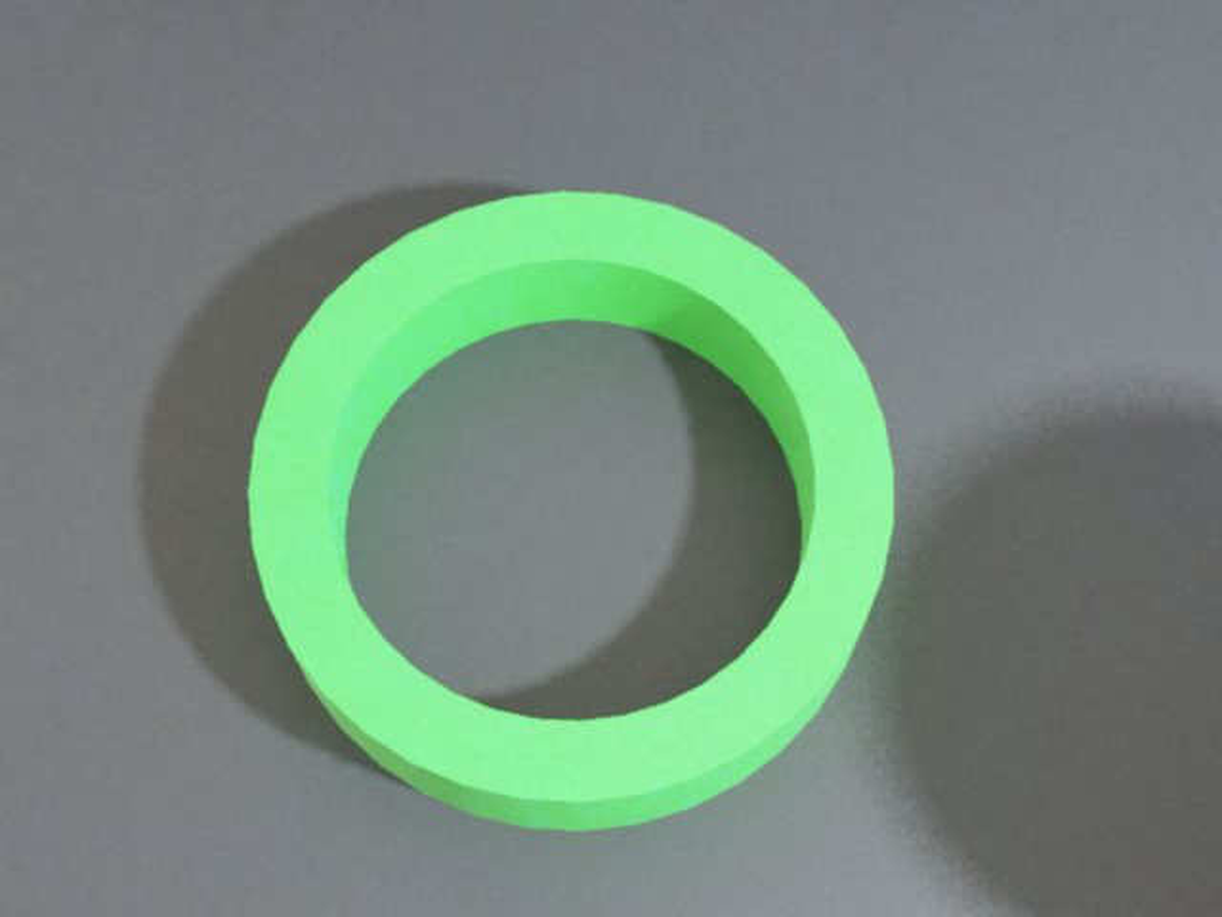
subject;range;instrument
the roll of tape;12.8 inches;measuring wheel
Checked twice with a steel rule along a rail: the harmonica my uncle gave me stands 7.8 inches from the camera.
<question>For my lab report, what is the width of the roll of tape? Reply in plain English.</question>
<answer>3.6 inches</answer>
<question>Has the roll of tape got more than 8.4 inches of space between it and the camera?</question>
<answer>Yes.</answer>
